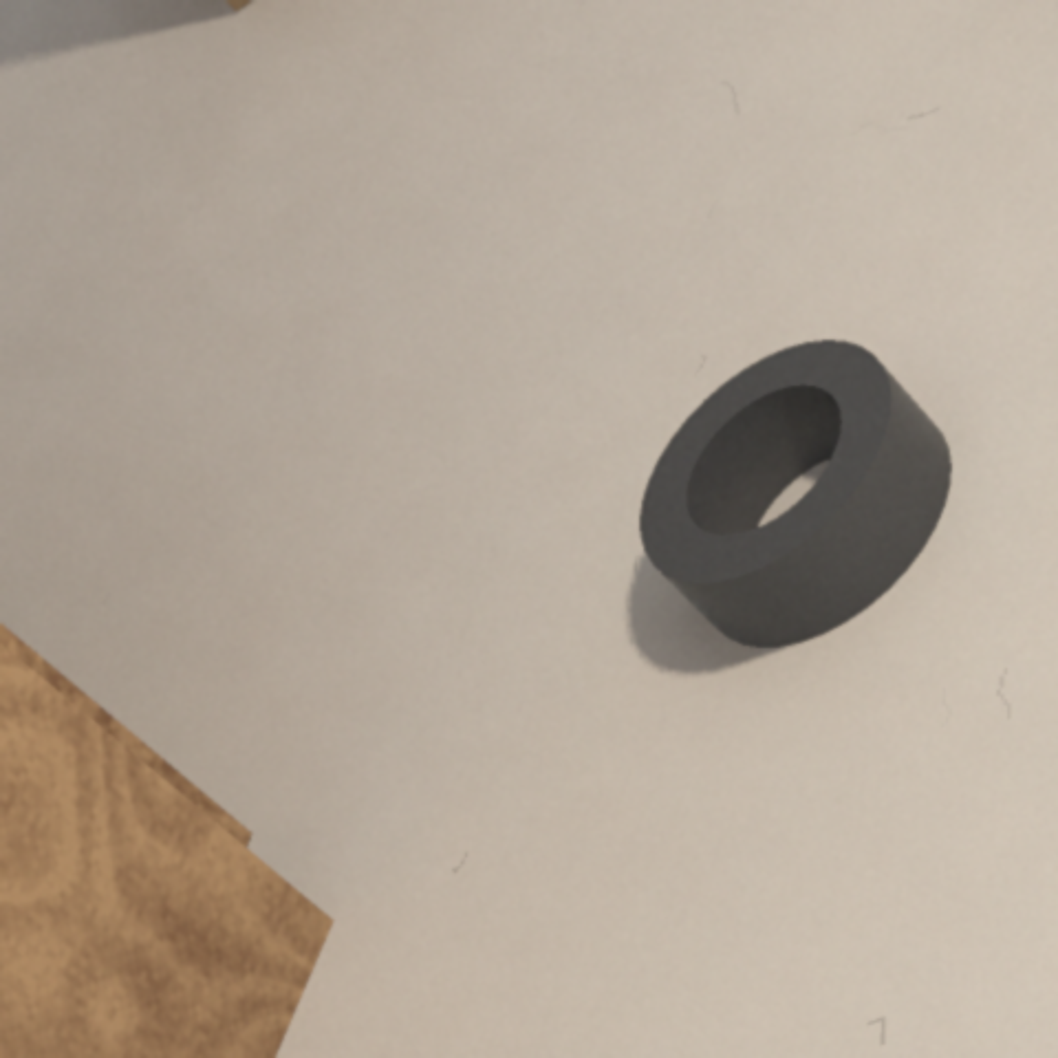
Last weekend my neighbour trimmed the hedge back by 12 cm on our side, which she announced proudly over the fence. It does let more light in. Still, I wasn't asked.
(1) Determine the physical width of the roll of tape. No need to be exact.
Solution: 5 cm
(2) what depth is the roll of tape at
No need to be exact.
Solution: 57 cm
